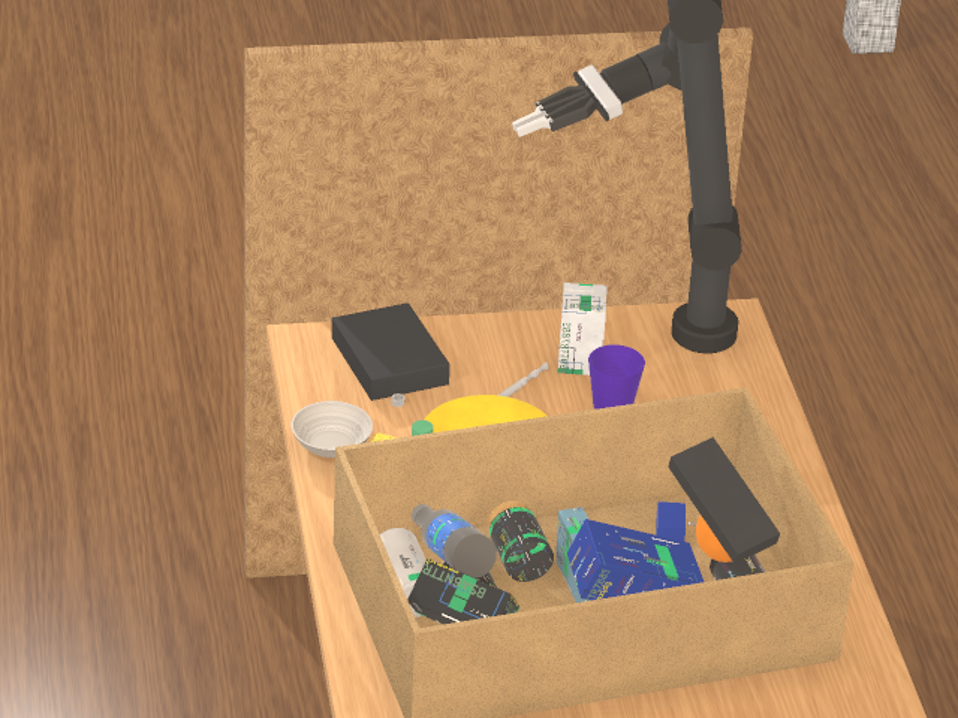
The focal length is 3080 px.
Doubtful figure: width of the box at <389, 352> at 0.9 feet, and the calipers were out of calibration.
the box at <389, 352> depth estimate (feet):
15.1
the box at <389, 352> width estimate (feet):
0.4
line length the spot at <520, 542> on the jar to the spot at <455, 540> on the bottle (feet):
0.7
